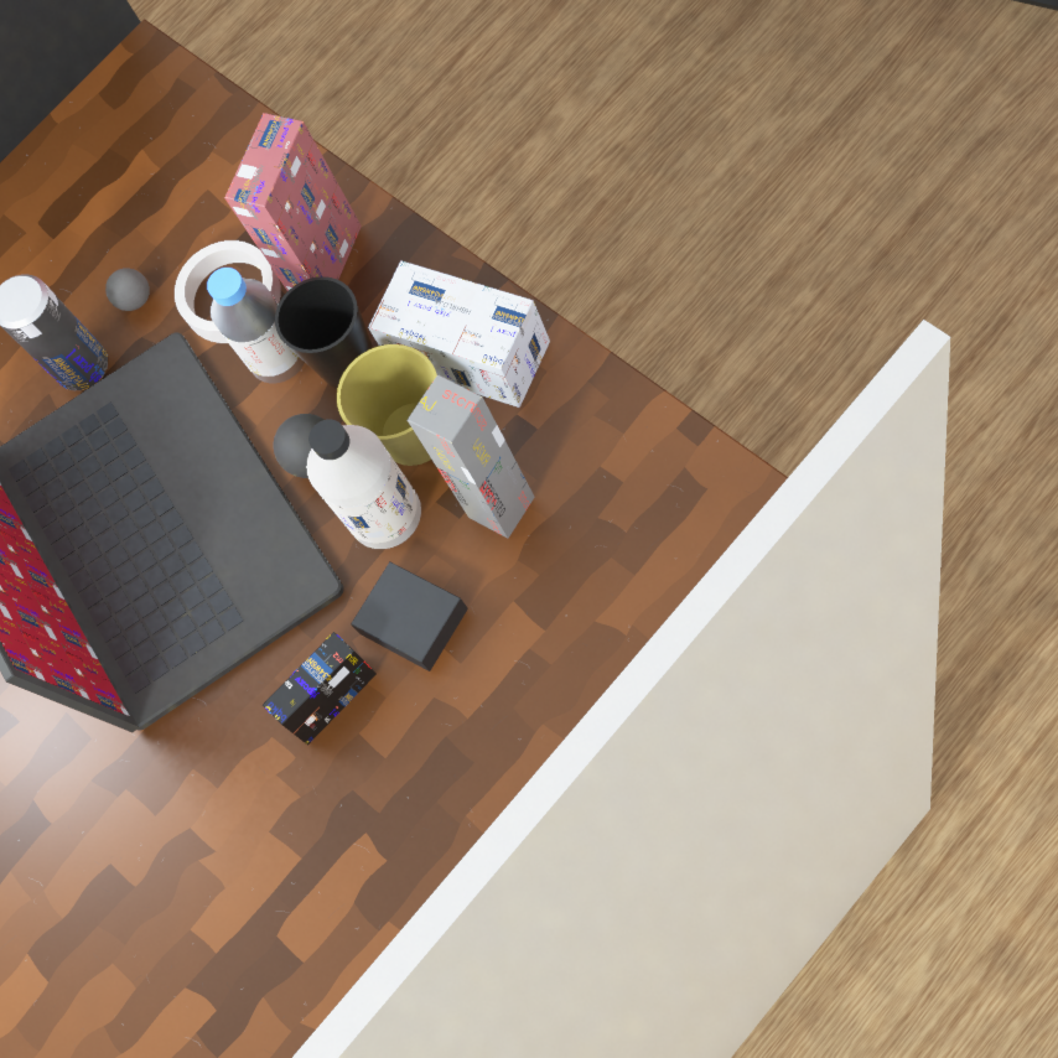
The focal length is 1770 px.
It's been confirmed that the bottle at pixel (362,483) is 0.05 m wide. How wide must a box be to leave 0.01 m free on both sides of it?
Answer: 0.07 m
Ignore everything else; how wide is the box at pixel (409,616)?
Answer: ~0.06 m
